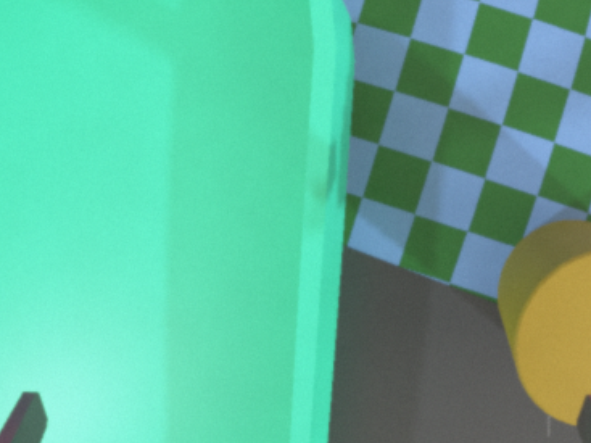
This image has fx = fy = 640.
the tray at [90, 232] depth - 18.4 centimetres
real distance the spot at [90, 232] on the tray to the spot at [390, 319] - 9 centimetres
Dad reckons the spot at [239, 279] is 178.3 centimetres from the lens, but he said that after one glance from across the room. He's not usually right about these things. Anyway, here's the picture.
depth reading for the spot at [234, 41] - 16.7 centimetres
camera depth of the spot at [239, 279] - 17.6 centimetres
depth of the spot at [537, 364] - 12.1 centimetres
